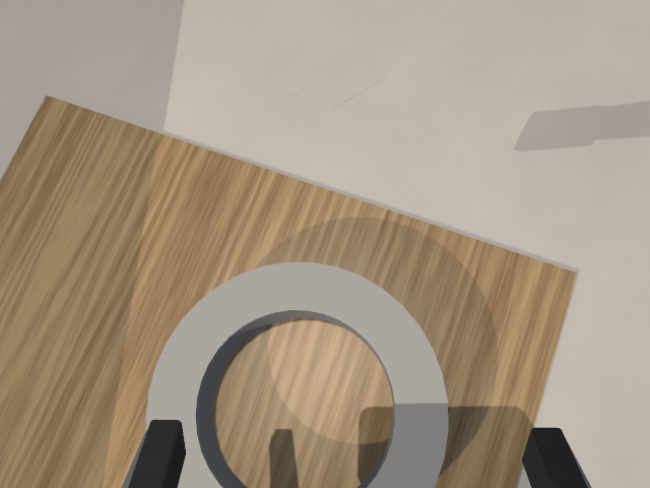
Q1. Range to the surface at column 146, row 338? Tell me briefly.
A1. Around 0.25 metres.

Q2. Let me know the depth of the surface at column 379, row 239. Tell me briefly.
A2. About 0.252 metres.

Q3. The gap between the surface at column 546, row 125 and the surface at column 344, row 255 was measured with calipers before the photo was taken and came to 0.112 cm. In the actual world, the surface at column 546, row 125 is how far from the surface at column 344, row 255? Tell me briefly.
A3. It looks closer to 0.112 metres, so I'd double-check that 0.112 cm.

